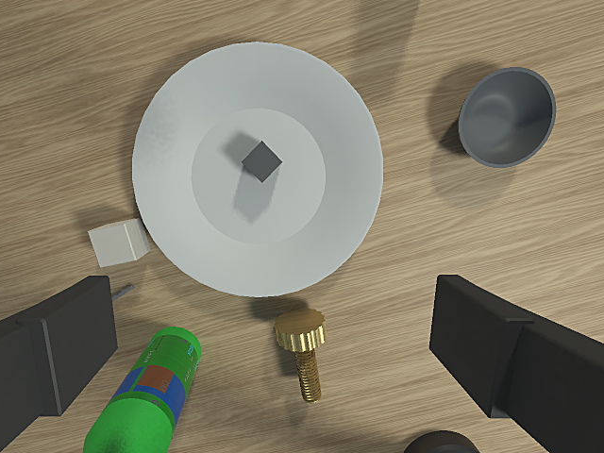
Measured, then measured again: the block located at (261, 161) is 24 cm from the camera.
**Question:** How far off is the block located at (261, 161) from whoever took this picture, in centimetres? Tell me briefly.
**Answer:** That's 24 cm.

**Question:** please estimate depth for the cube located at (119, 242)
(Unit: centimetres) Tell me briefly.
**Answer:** Depth: 23.3 cm.

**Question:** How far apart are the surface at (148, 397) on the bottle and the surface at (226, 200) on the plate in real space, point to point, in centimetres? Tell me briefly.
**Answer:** I get 16.7 cm.

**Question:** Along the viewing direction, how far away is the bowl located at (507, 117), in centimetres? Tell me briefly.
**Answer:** It's 28.2 cm away.

